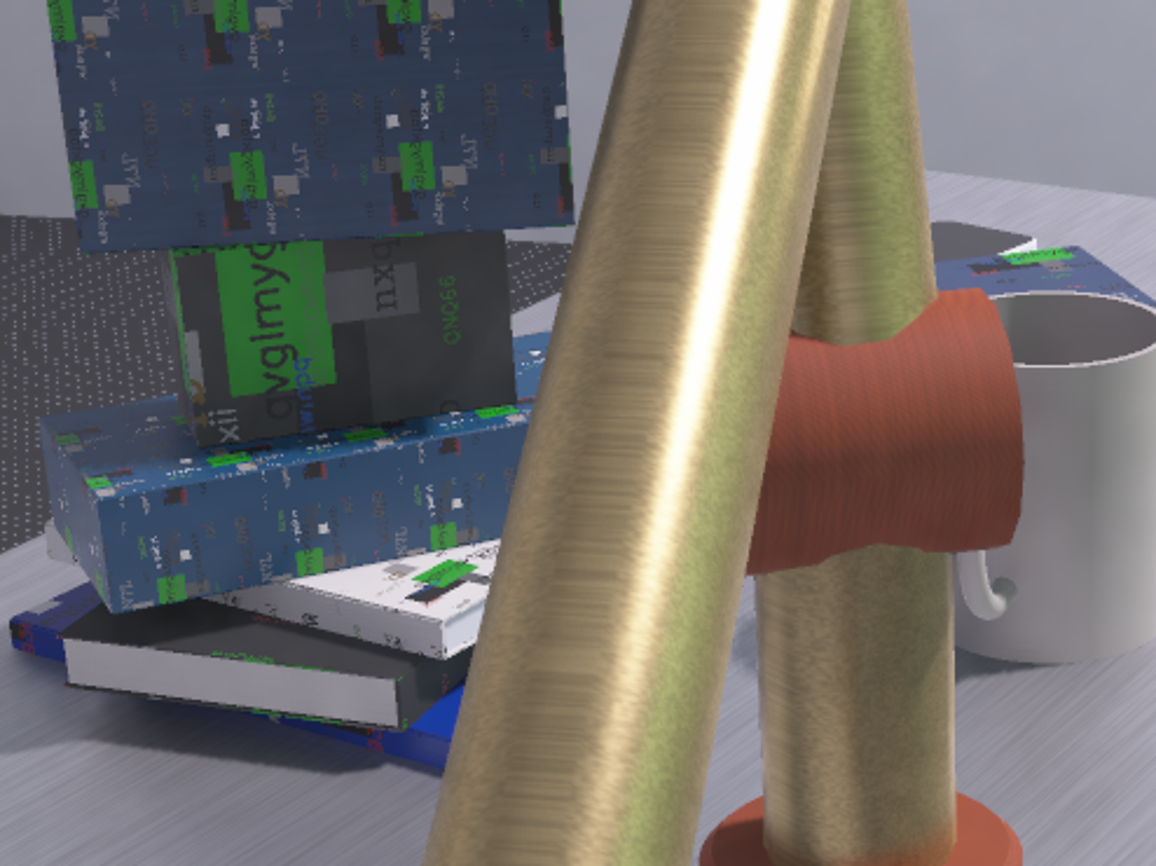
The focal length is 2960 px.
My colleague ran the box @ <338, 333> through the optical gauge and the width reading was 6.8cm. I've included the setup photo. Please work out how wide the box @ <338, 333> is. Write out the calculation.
Real size = 6.8 cm (your figure)
No estimate is needed, so the answer is 6.8 cm.
